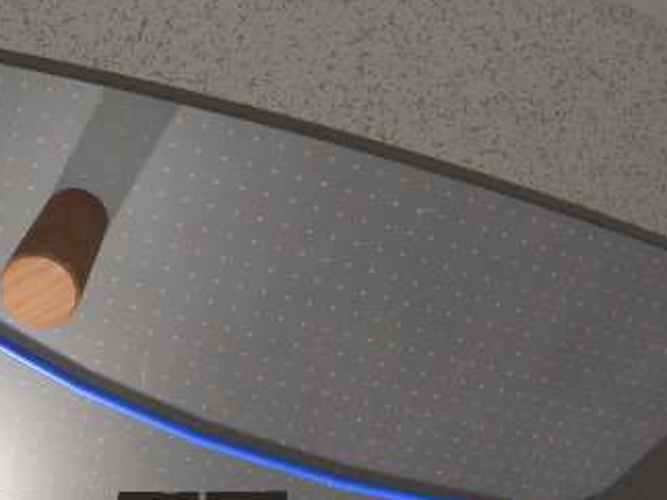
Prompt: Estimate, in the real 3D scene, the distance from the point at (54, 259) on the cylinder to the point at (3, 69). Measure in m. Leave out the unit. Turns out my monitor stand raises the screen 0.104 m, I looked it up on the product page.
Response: 0.101

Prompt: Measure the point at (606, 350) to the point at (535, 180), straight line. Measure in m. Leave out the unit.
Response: 1

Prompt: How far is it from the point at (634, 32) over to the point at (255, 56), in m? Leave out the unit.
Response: 0.687

